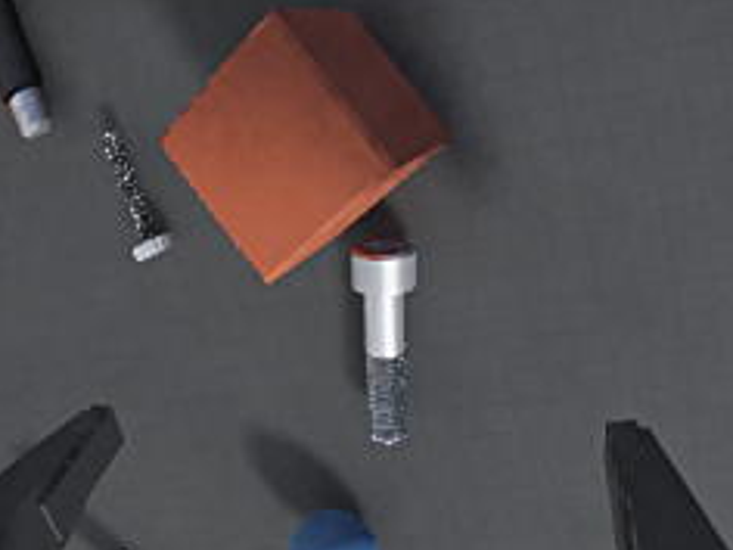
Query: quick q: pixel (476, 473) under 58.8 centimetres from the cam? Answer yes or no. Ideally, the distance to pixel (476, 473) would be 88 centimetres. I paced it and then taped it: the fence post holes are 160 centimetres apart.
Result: yes
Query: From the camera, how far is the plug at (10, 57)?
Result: 18.4 centimetres
